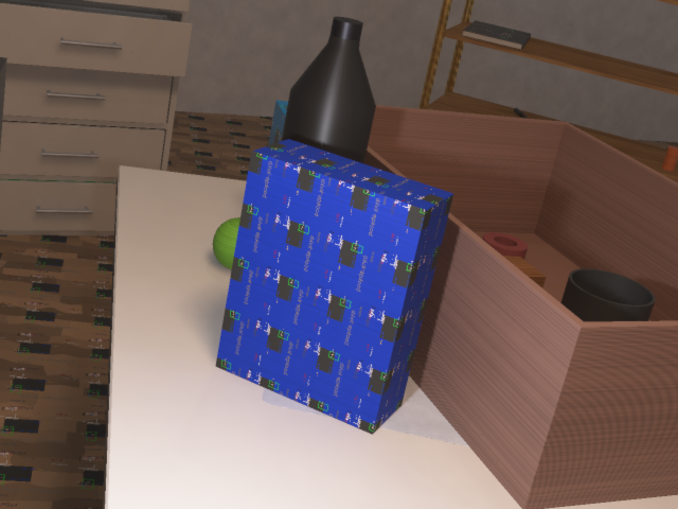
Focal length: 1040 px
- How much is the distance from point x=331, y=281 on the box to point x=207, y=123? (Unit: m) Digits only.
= 3.225
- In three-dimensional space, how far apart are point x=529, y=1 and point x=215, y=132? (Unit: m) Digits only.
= 1.619
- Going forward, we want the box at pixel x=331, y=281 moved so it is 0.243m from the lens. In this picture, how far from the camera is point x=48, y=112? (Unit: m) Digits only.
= 2.613
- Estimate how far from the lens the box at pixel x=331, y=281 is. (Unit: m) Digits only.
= 0.89
